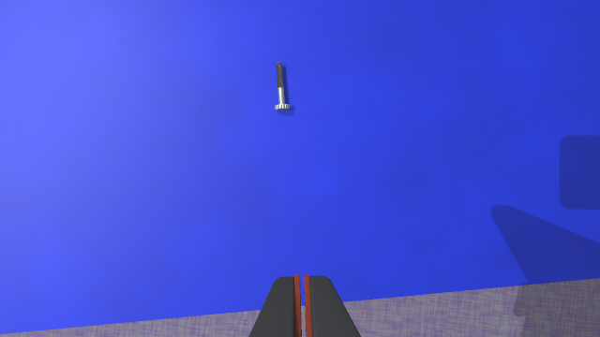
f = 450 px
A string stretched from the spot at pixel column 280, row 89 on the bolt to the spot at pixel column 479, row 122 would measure 13.7 centimetres.
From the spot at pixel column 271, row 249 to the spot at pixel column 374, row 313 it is 8.1 centimetres.
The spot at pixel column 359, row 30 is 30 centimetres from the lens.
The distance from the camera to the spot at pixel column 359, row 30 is 30 centimetres.
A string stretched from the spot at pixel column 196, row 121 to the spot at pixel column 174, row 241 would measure 7.8 centimetres.
